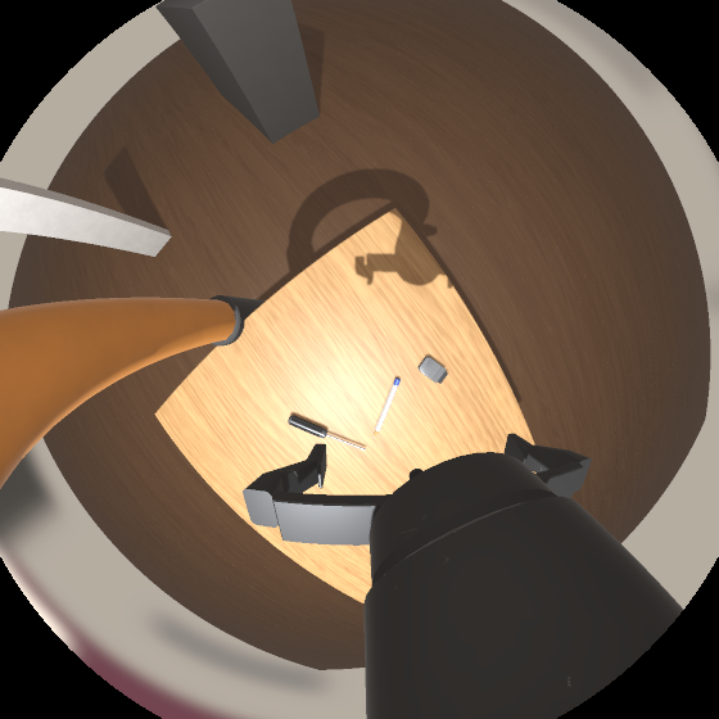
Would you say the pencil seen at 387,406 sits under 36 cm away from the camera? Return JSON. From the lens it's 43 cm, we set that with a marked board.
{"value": false}
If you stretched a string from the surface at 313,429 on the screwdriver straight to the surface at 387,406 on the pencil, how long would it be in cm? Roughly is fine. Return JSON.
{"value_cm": 13}
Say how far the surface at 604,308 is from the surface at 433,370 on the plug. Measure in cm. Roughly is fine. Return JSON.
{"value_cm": 169}
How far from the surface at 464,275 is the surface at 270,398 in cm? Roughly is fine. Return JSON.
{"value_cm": 106}
